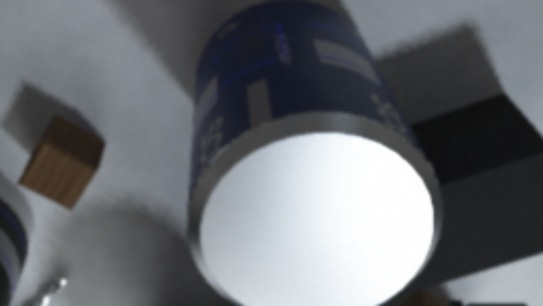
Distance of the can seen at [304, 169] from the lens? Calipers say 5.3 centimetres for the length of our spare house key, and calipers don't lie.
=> About 19.2 centimetres
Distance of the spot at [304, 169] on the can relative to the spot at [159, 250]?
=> About 16.5 centimetres
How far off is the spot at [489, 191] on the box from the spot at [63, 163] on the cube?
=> About 16.7 centimetres
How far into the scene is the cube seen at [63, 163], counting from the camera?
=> About 28.1 centimetres
